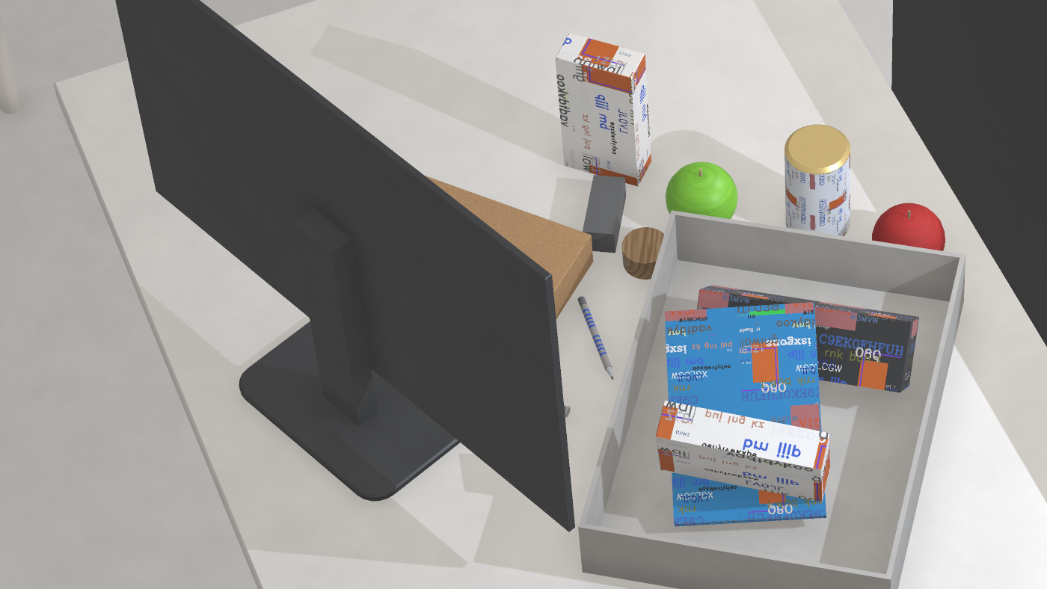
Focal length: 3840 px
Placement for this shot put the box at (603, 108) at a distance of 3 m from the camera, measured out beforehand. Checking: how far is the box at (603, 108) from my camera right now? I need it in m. 3 m.
